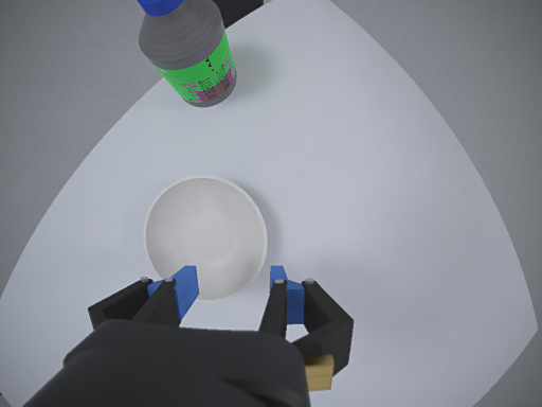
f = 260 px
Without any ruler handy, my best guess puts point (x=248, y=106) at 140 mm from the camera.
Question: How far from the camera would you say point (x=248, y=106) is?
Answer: Roughly 254 mm

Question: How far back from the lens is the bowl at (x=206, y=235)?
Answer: Roughly 252 mm

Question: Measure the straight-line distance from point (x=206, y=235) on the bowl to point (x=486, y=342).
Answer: Roughly 430 mm

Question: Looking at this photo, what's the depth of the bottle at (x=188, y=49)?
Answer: Roughly 150 mm

